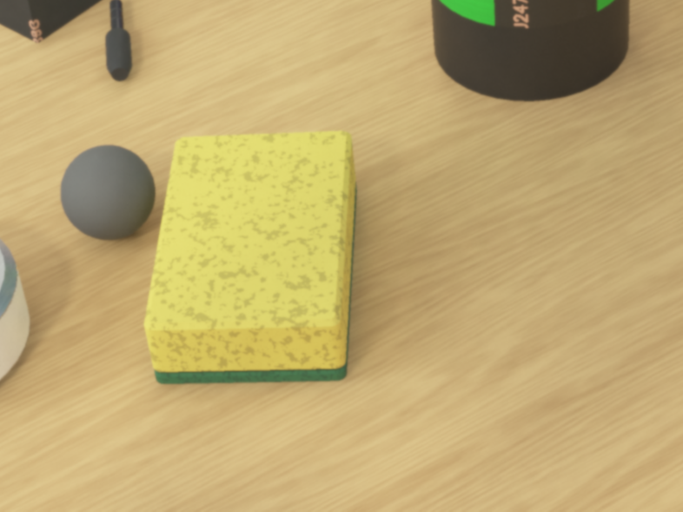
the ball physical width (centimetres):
3.9
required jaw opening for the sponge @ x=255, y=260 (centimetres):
7.6
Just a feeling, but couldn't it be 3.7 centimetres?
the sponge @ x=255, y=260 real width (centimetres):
7.6
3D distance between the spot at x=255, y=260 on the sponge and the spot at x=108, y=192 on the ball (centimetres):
7.6
